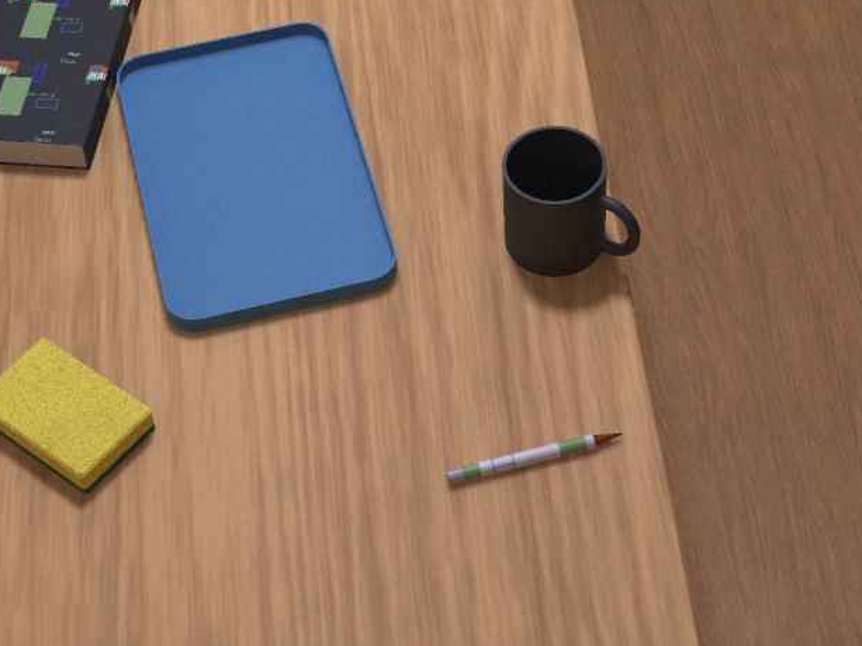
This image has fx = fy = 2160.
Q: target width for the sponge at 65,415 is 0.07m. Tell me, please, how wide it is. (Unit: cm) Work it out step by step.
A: Depth ≈ 156.5 cm
Opposite edges: (34, 457), (94, 372)
Apparent span = sqrt((94 - 34)^2 + (457 - 372)^2) = 104 px
True span = depth * apparent span / focal length = 156.5 * 104 / 2160 = 7.5 cm
